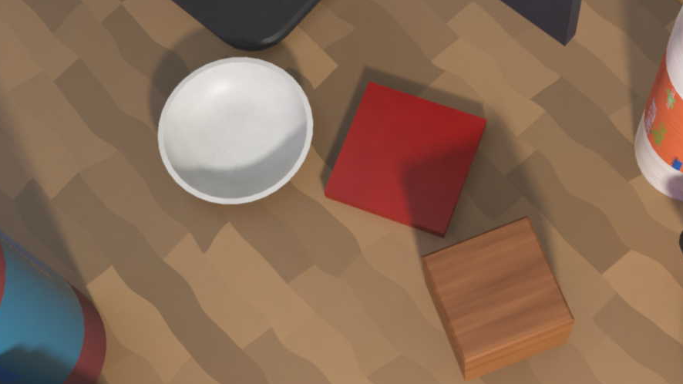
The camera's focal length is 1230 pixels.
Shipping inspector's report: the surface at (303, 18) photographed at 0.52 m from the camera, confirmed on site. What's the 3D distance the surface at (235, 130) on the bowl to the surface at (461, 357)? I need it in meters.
0.139 m
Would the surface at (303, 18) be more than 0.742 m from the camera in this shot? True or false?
false
